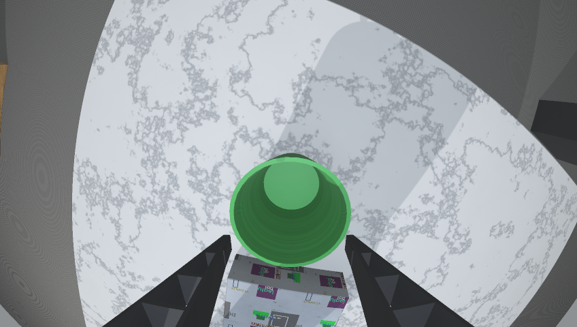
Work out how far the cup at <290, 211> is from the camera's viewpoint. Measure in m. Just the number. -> 0.243
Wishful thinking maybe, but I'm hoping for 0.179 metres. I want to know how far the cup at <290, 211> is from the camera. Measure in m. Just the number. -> 0.243
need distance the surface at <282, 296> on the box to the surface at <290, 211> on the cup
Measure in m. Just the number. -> 0.084
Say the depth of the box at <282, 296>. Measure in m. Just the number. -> 0.224
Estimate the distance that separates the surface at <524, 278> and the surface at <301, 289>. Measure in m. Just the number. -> 0.415
